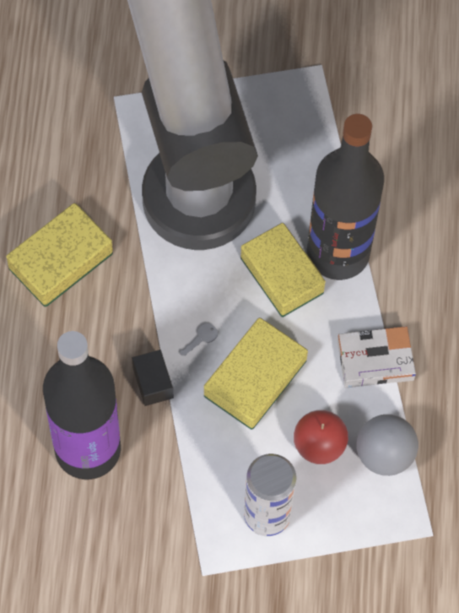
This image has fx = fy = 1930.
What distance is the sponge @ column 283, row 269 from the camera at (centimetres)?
roughly 225 centimeters

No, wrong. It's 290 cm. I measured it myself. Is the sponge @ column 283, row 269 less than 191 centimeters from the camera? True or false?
false

